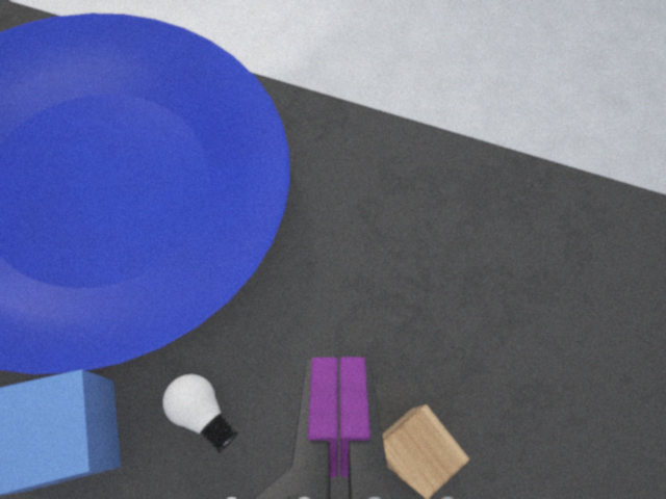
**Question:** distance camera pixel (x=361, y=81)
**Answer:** ~118 centimeters

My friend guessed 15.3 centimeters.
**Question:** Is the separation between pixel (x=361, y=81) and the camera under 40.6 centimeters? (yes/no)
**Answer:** no

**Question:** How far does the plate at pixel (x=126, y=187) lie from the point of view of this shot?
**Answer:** ~30.4 centimeters

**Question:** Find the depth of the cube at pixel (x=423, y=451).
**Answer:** ~23.6 centimeters

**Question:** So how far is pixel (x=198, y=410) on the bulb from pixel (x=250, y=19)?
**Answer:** ~118.4 centimeters

